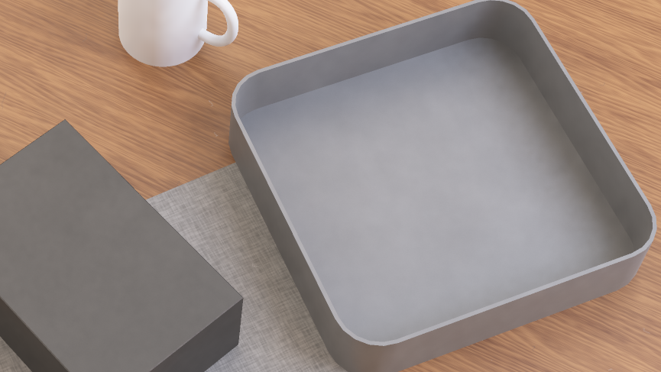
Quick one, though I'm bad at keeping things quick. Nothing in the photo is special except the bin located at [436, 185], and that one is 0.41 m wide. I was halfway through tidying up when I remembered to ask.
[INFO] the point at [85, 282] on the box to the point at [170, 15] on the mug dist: 0.38 m
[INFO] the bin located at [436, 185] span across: 0.41 m
